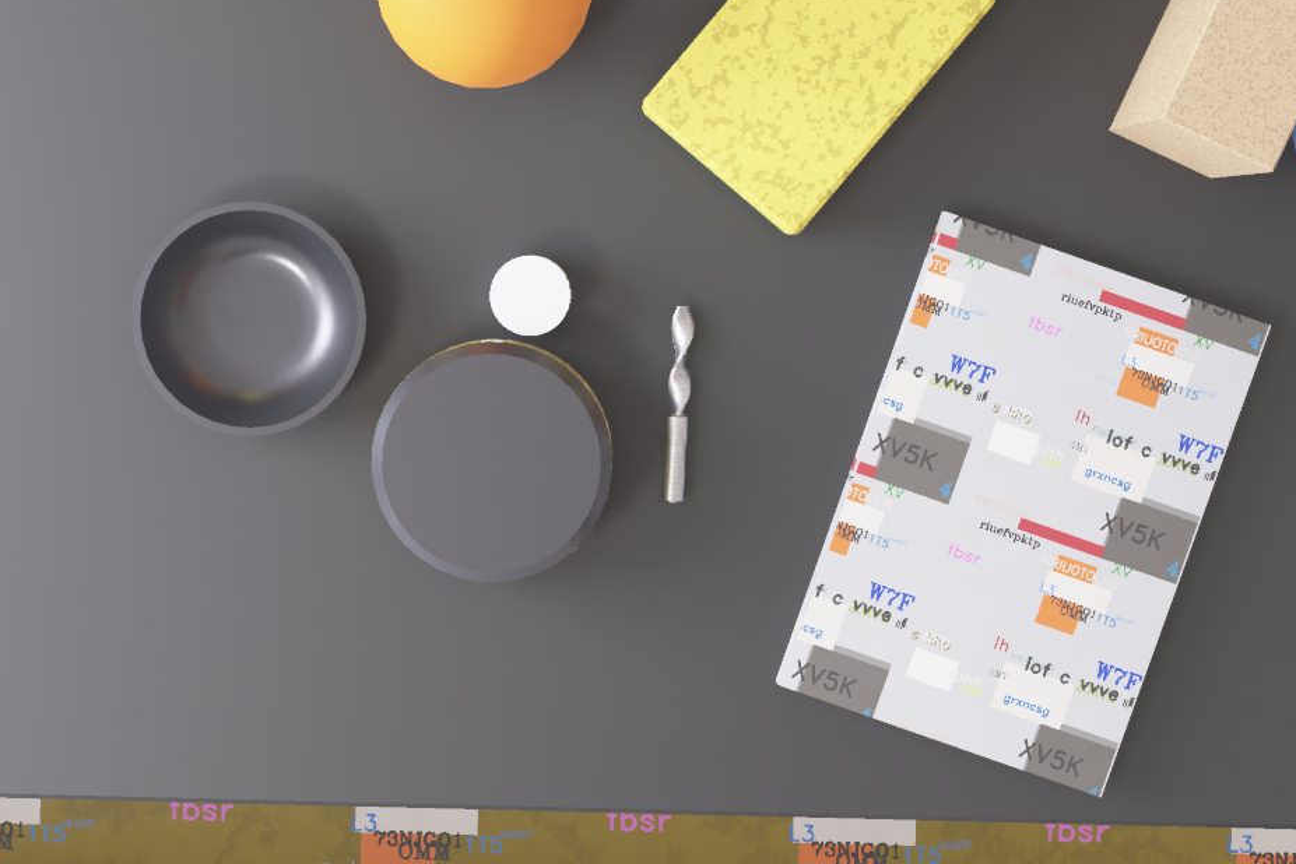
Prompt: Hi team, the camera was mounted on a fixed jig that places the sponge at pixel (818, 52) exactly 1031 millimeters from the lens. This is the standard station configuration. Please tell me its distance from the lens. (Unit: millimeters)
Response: 1031

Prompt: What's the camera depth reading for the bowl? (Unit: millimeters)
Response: 1062

